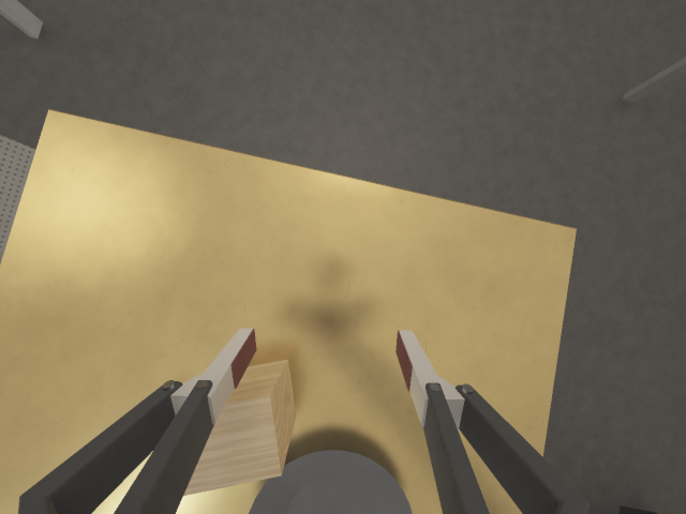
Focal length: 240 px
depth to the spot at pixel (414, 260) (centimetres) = 25.9
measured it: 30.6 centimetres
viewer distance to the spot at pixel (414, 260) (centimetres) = 30.6
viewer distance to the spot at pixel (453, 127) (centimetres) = 138
